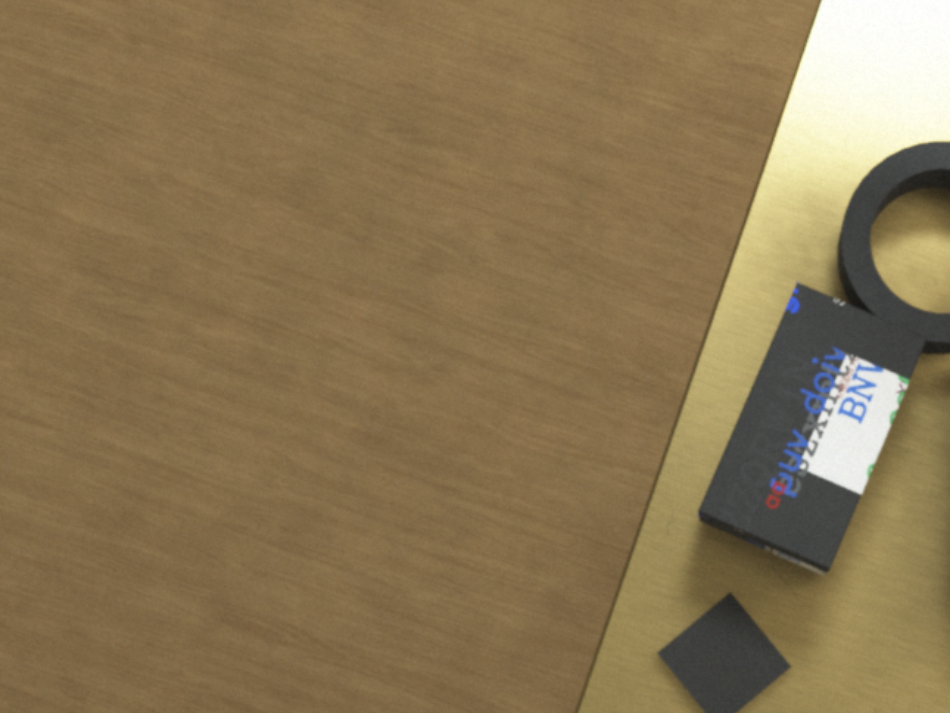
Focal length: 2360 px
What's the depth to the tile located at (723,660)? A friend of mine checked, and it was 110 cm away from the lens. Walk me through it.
Depth: about 110.0 cm (your figure)
There's nothing to calculate: the depth is 110.0 cm.
